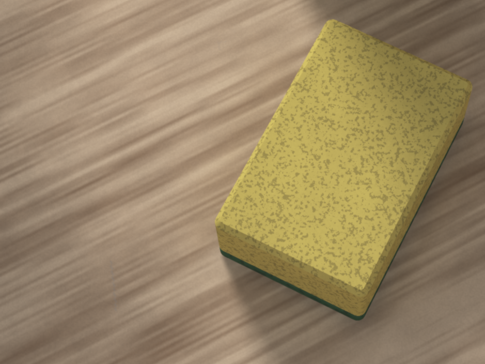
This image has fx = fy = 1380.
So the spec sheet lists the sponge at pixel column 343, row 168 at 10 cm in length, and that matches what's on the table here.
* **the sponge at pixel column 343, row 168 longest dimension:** 10 cm
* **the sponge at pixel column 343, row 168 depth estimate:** 50.9 cm
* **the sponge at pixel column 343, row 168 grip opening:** 6.6 cm
